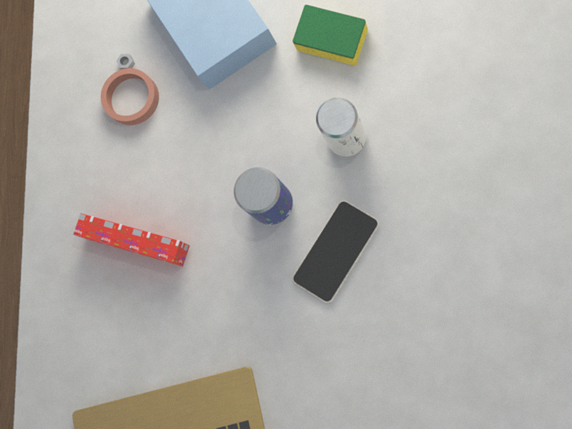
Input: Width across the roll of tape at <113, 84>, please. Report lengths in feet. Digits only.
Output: 0.3
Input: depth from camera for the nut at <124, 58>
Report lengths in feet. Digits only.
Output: 4.9
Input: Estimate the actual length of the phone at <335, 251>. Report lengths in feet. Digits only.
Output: 0.5
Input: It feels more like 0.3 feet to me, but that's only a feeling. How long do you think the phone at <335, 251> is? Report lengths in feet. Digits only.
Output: 0.5
